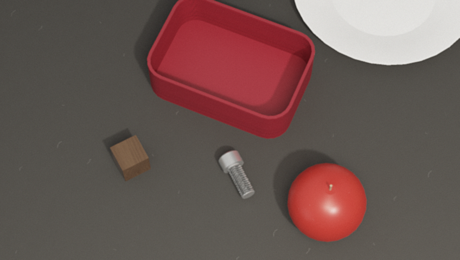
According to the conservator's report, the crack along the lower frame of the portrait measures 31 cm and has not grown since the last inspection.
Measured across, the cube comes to 3 cm.
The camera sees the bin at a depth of 114 cm.
